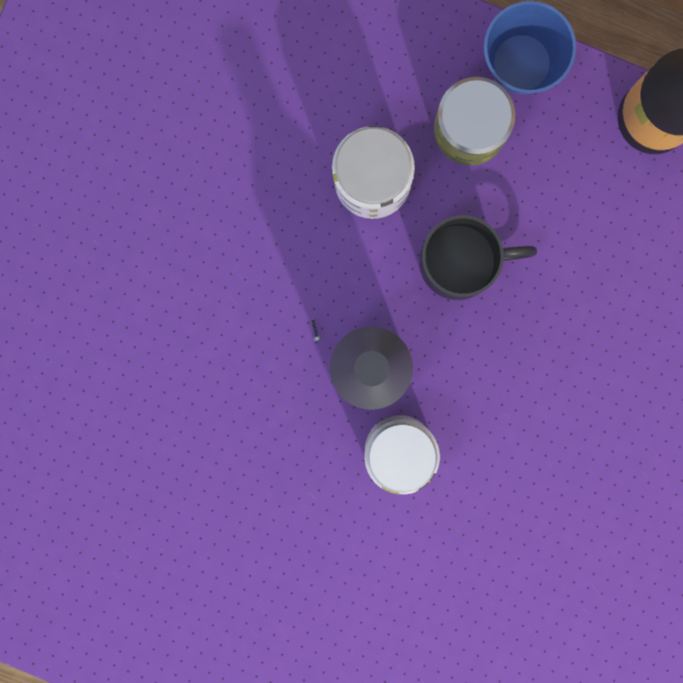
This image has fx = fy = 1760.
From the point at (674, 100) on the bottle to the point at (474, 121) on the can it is 0.2 metres.
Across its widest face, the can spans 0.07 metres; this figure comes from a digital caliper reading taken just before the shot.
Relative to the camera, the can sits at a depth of 1.65 metres.
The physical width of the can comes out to 0.07 metres.
